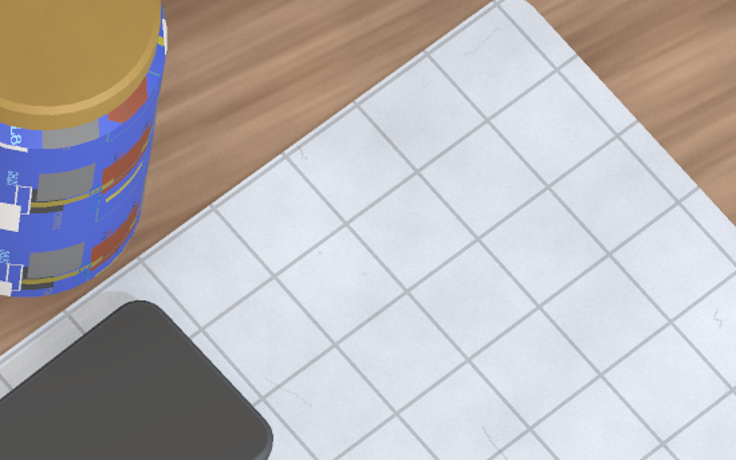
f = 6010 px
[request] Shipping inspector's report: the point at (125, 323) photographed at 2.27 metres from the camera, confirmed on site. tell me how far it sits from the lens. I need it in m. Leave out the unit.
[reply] 2.27
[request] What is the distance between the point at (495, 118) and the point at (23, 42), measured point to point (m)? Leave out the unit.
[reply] 0.25
